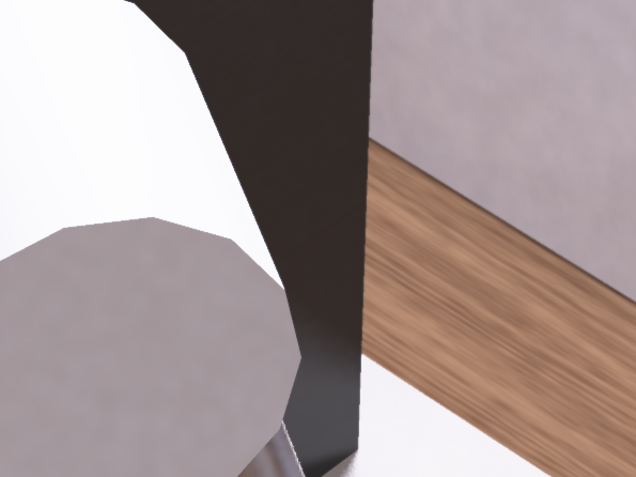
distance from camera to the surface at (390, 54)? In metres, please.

It's roughly 3.9 m from the lens.

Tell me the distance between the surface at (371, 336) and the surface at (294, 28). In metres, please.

Close to 1.79 m.

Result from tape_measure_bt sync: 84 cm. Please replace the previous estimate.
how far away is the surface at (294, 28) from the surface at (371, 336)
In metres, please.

Straight line: 0.84 m.

